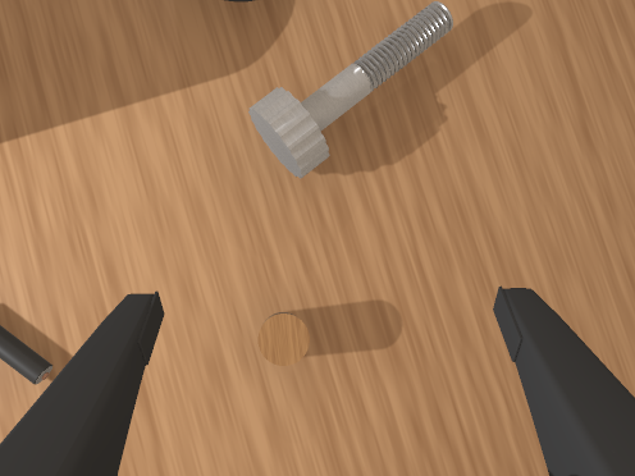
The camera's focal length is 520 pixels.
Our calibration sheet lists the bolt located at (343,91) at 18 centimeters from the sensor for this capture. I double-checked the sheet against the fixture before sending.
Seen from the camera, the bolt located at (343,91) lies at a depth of 18 centimeters.
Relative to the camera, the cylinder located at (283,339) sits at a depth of 17 centimeters.
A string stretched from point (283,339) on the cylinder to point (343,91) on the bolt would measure 8.7 centimeters.
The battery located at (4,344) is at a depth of 17.3 centimeters.
